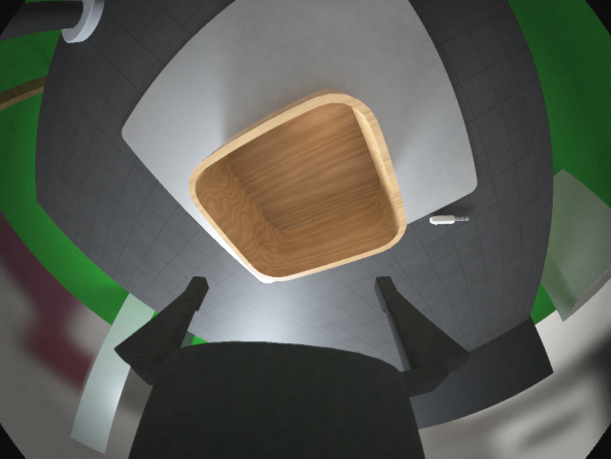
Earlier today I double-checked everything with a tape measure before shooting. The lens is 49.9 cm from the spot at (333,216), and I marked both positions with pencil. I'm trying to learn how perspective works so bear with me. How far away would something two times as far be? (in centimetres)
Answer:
99.8
